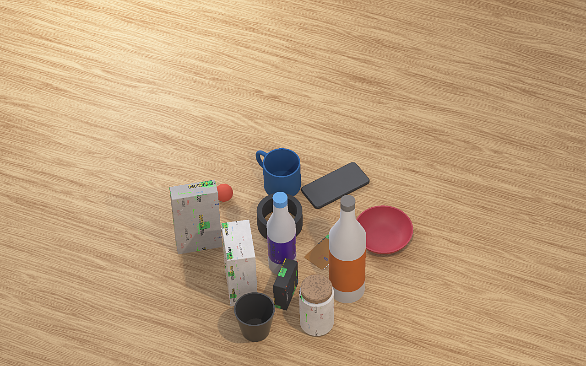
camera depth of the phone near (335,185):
3.9 meters.
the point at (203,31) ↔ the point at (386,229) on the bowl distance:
0.7 meters.
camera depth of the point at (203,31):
4.2 meters.
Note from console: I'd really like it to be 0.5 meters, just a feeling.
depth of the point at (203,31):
4.2 meters.
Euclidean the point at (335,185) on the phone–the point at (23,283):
0.7 meters.
